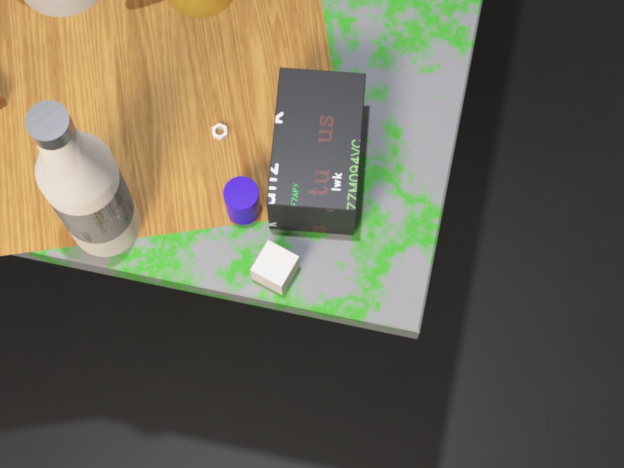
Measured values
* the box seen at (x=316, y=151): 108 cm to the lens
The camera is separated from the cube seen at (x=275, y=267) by 109 cm.
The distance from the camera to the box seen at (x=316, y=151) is 108 cm.
